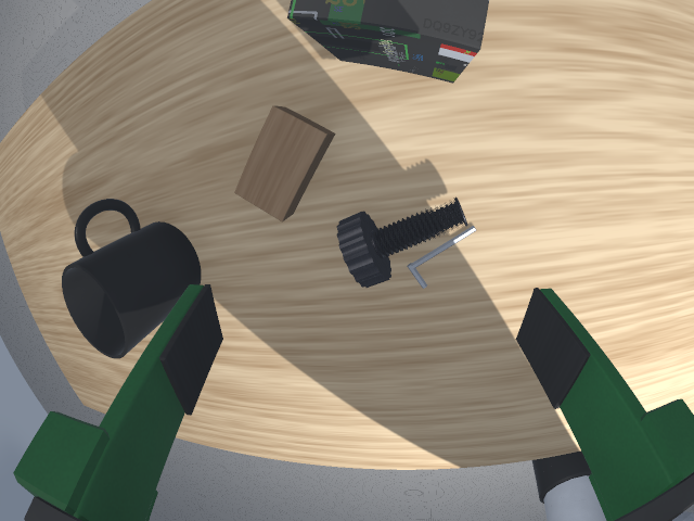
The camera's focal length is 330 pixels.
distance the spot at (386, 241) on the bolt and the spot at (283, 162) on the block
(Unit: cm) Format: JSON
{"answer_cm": 8.4}
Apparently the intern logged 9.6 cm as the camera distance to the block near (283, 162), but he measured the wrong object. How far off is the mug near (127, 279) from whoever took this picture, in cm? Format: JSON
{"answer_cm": 19.9}
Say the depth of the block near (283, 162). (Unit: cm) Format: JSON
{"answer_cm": 20.5}
